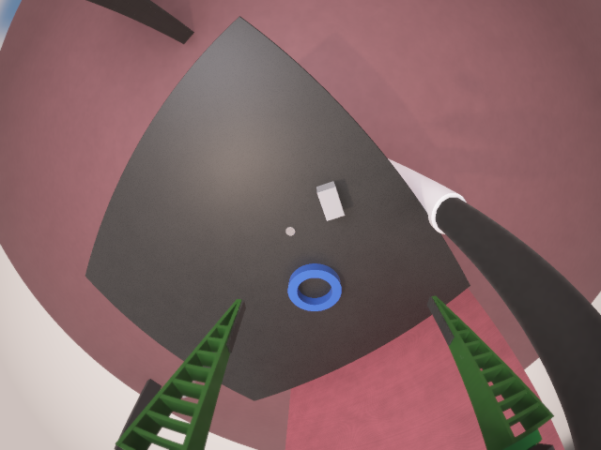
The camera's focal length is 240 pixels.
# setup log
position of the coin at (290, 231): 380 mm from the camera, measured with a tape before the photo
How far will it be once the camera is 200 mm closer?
180 mm.
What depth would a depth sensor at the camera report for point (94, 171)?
Approximately 1030 mm.
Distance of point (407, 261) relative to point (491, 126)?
Approximately 1032 mm.
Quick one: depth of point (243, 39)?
Approximately 267 mm.
